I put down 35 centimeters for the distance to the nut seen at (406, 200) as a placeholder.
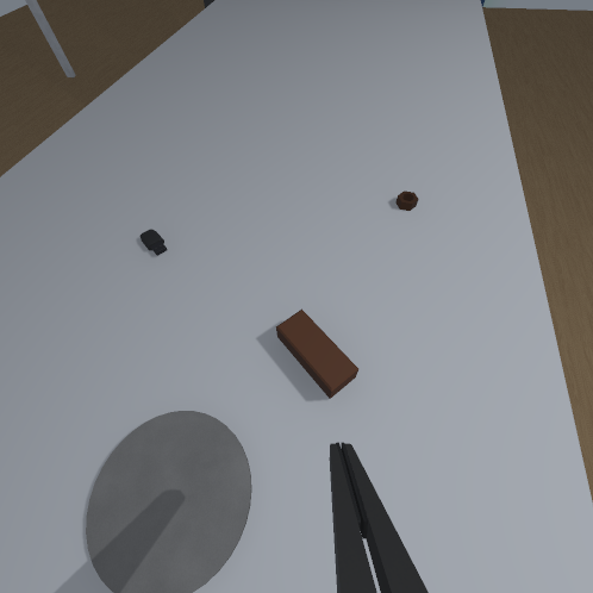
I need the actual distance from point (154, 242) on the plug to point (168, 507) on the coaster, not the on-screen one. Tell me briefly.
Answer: Looks like 23.4 centimeters.
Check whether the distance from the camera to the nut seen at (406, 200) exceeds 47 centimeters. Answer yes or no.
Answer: No.
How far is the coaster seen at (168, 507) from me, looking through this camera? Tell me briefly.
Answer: 19.8 centimeters from the camera.
